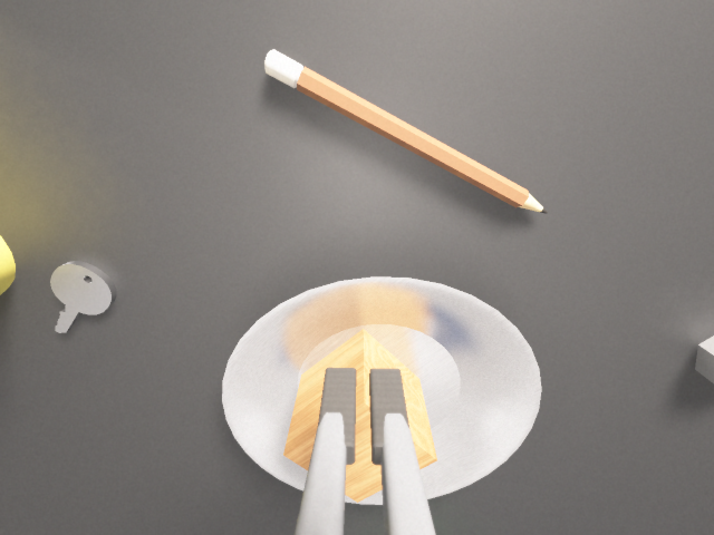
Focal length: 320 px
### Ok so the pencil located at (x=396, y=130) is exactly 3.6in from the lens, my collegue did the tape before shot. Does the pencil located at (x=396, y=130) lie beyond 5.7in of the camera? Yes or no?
No.

